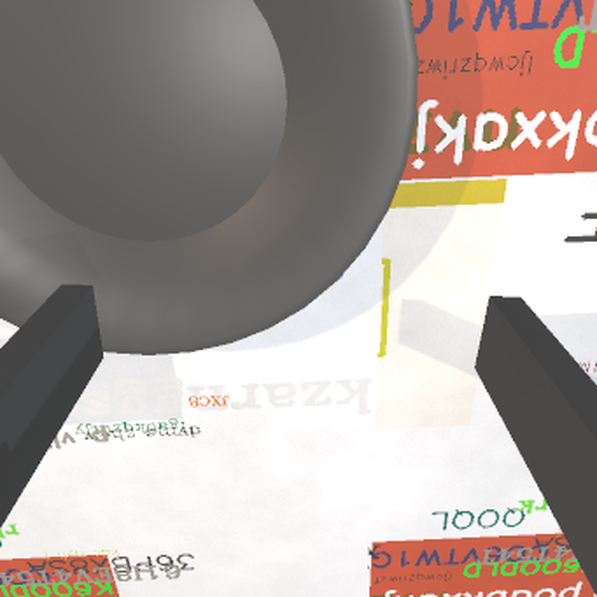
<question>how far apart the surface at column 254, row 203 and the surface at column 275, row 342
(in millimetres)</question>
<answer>62 millimeters</answer>
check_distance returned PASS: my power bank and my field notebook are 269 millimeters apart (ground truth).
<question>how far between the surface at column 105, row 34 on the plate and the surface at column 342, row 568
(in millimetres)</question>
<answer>274 millimeters</answer>
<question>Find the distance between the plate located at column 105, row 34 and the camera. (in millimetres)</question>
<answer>130 millimeters</answer>
